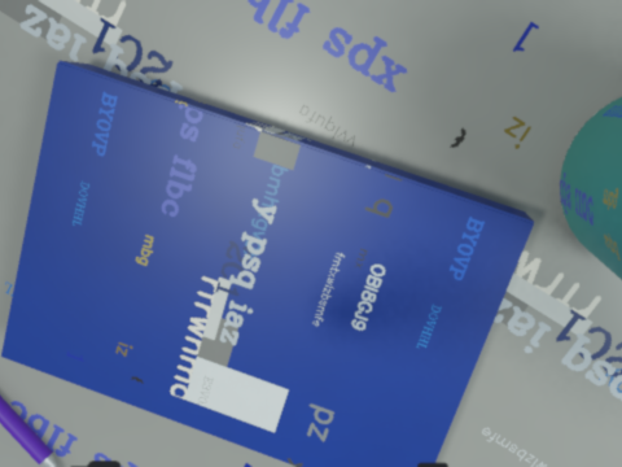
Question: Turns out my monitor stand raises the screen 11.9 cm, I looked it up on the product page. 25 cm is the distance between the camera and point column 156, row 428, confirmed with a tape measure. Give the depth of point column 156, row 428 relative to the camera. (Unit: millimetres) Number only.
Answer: 250

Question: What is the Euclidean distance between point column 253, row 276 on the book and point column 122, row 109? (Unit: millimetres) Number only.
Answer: 71

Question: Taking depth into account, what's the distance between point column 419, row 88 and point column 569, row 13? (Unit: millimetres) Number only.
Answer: 53

